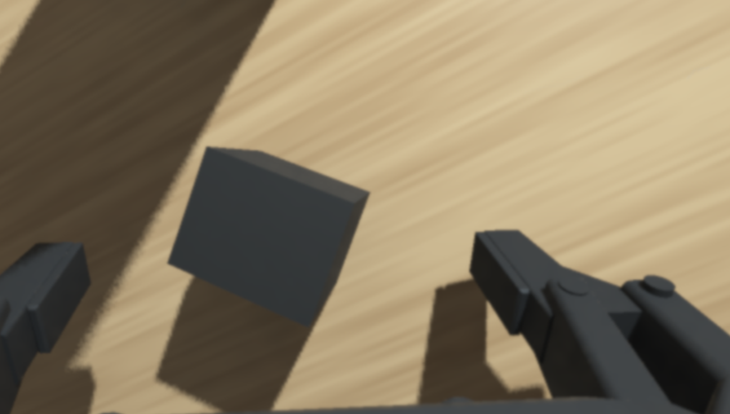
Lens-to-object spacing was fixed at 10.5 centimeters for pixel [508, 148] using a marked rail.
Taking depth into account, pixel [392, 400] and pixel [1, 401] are 7.7 centimeters apart.
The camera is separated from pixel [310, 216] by 7.9 centimeters.
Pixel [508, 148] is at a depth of 10.5 centimeters.
